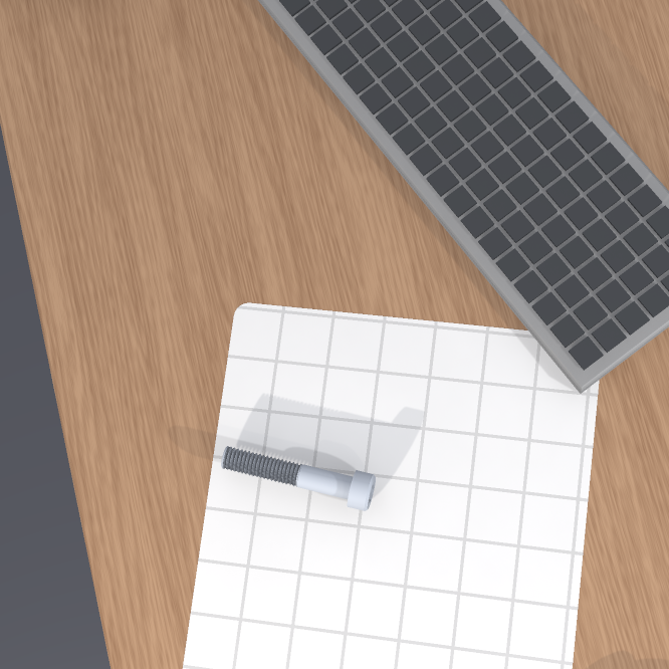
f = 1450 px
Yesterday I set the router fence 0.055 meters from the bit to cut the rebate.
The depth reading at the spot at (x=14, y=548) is 1.683 meters.
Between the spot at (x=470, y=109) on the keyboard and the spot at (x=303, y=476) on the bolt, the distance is 0.276 meters.
